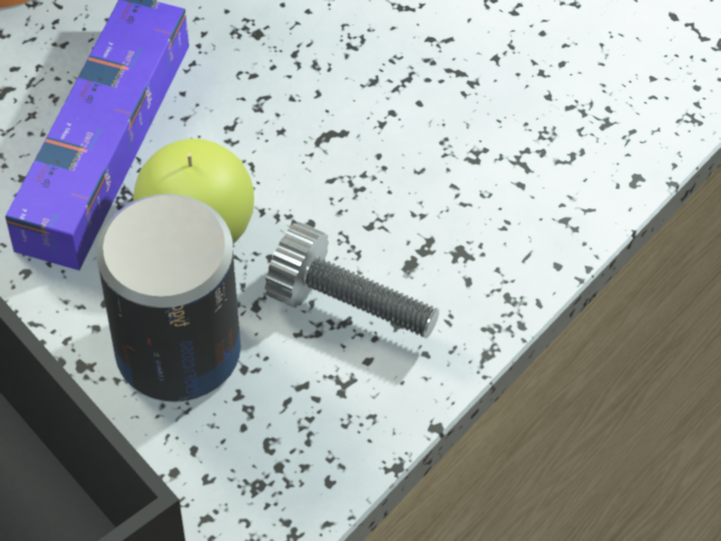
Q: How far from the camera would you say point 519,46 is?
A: about 130.9 centimeters
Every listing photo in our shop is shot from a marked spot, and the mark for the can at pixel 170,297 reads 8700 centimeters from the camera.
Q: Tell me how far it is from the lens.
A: I think there's been a mix-up: it looks like 106.8 centimeters, not 8700 centimeters.
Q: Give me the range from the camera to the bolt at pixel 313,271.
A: about 117.2 centimeters
